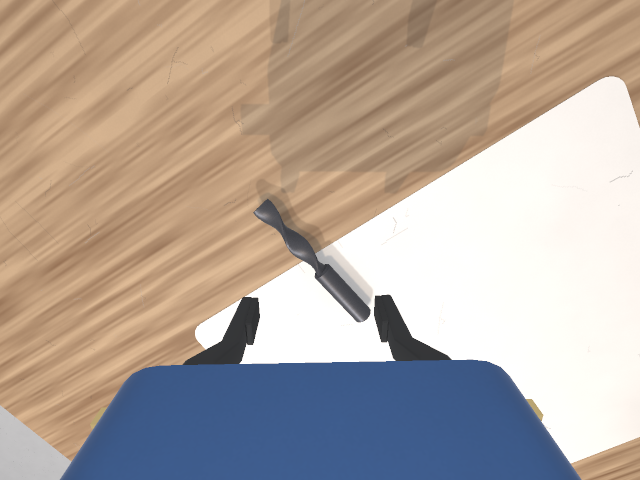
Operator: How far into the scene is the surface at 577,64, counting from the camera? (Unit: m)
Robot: ~0.168 metres.
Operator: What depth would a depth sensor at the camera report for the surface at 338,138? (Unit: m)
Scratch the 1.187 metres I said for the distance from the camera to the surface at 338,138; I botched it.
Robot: ~0.181 metres.
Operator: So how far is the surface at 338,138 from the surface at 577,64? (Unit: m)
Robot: ~0.118 metres.
